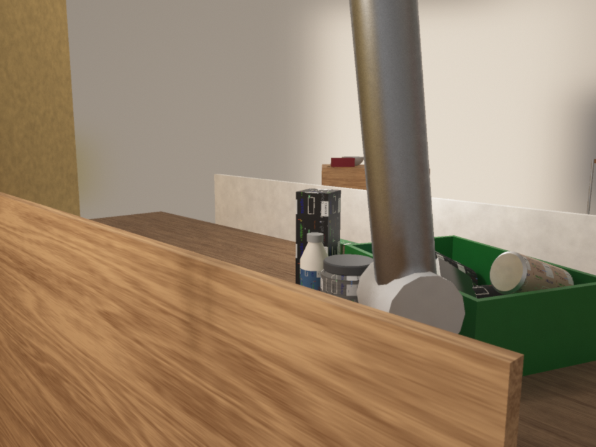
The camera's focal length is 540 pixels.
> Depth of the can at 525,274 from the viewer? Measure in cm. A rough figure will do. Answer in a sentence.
It's 78 cm away.
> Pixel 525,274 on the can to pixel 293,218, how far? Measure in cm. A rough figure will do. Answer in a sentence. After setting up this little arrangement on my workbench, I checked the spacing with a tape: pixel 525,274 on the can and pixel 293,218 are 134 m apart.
That 134 m doesn't fit this picture. I'd estimate 134 cm.
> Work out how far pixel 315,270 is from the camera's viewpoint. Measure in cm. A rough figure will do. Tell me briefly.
Close to 96 cm.
